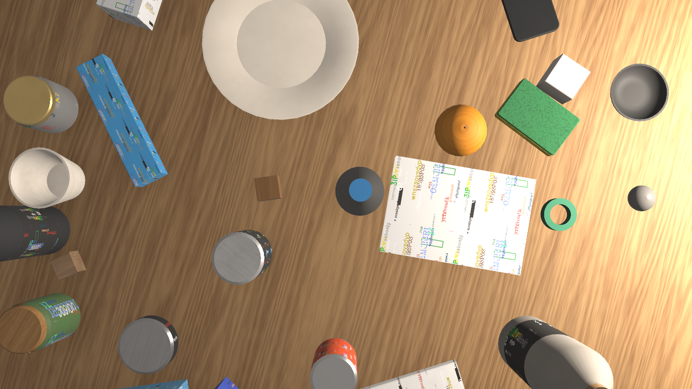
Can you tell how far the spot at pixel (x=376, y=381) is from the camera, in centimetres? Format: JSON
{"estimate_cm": 104.8}
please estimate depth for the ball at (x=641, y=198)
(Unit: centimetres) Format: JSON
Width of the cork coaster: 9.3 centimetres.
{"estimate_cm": 101.5}
